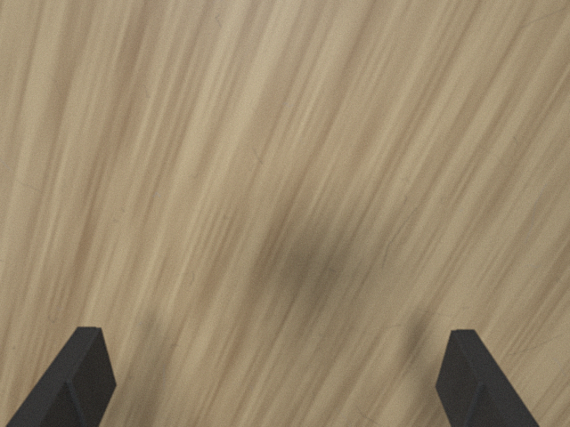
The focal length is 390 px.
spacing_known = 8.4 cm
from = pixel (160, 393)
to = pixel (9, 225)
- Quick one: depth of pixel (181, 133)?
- 12.7 cm.
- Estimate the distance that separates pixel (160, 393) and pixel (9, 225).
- 8.4 cm.
